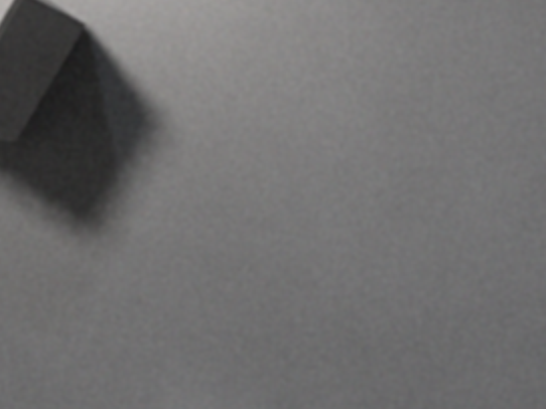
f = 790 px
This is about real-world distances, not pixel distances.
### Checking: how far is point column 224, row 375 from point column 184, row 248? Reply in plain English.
Looks like 27 mm.

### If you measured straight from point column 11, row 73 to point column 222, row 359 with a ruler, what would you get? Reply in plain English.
Somewhere around 66 mm.

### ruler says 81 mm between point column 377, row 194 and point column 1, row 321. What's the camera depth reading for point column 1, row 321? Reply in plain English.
That's 172 mm.

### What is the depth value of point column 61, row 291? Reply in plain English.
It's 170 mm away.

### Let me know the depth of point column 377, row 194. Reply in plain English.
Depth: 160 mm.

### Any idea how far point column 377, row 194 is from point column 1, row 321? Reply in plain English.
81 mm, as you mentioned.

